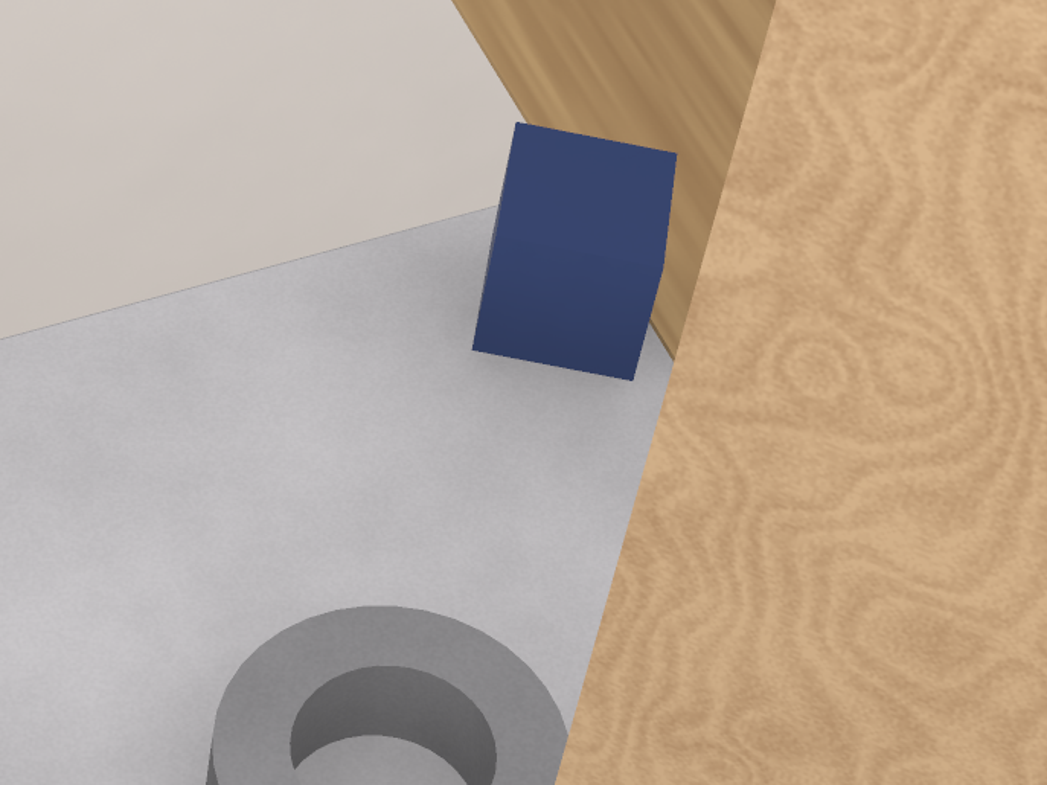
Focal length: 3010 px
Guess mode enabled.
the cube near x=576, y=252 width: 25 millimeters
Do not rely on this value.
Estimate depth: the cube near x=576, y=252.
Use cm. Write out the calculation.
True size ≈ 3.0 cm
Endpoints: (492, 235), (662, 269)
Size in the image = √((662 - 492)² + (269 - 235)²) = 173 px
Distance from the camera = focal length · true size / size in the image = 3010 · 3.0 / 173 = 52.2 cm
